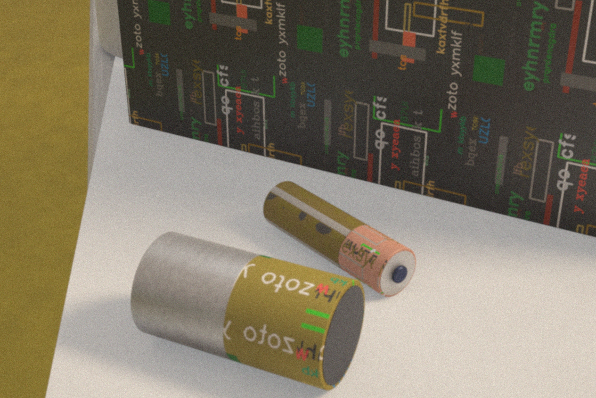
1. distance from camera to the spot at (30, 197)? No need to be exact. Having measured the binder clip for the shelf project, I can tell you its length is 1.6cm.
173cm
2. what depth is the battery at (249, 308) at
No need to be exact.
20cm
